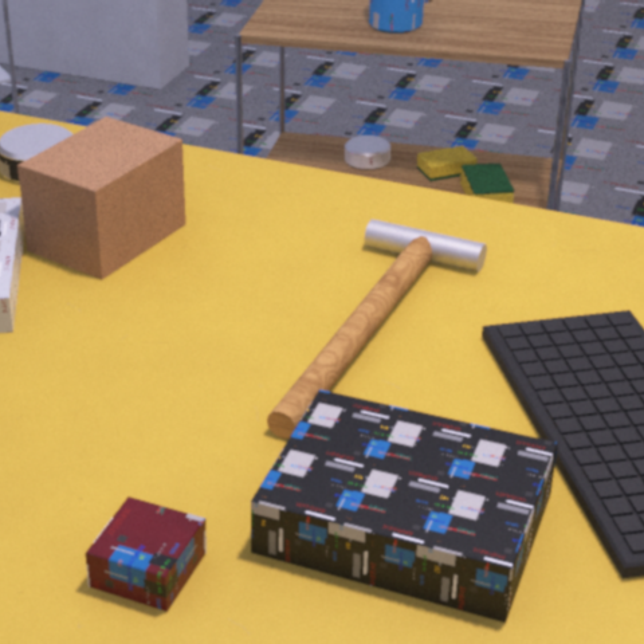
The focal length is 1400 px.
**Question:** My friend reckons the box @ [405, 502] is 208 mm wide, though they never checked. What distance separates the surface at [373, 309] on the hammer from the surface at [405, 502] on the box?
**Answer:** 284 mm

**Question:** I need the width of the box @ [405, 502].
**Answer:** 182 mm

